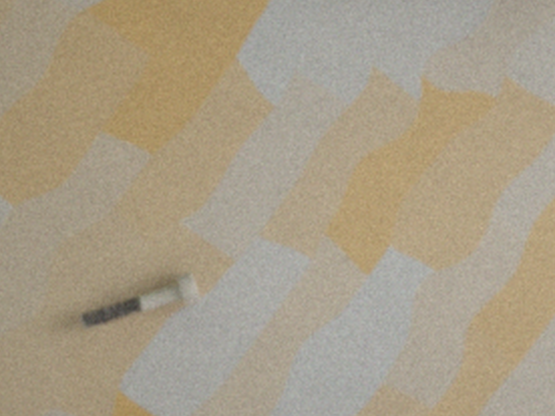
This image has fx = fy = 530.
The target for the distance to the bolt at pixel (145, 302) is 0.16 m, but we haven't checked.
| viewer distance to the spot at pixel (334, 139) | 0.2 m |
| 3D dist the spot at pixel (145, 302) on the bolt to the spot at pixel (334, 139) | 0.09 m |
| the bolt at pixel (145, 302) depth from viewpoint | 0.18 m |
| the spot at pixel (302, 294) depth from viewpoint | 0.2 m |
